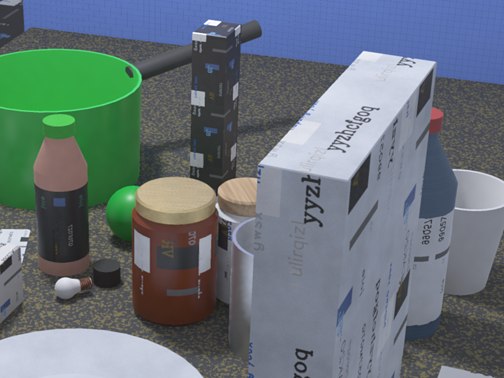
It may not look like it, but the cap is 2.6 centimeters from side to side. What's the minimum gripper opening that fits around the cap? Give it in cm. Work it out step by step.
Real size ~ 2.6 cm (as stated)
So the width is 2.6 cm.
